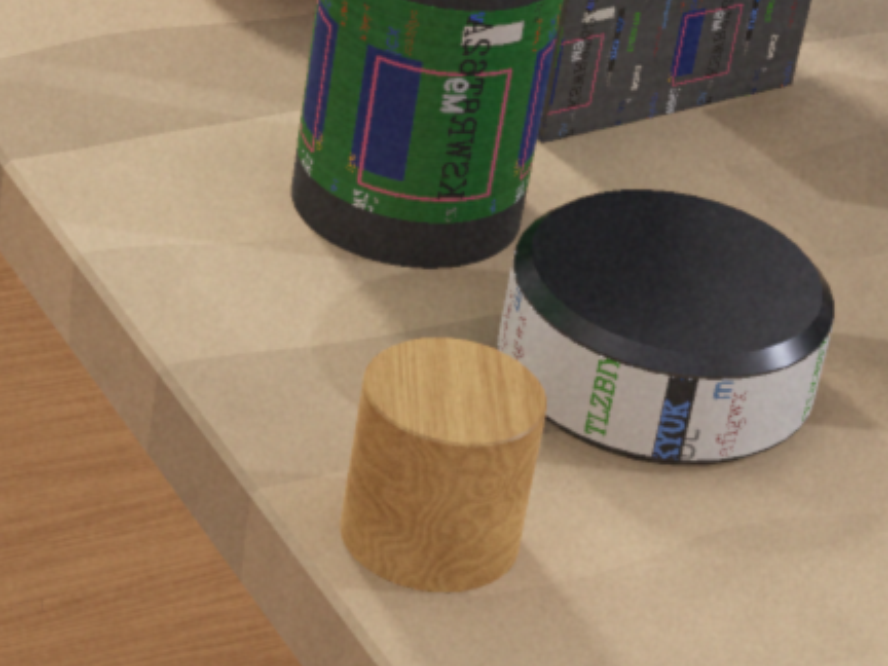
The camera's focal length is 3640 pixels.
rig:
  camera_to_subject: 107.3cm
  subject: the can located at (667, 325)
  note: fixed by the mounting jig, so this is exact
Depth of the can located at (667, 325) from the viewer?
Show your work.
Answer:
Depth ≈ 107.3 cm, as given
Answer: 107.3 cm
